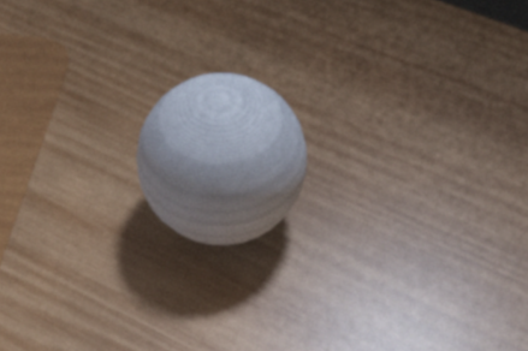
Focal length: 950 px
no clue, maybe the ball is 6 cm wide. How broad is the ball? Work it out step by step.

Depth ≈ 30.6 cm
Edges: (136, 159), (306, 159)
Size in the image = 306 - 136 = 170 px
Real size = depth × size in the image / focal length = 30.6 × 170 / 950 = 5.5 cm
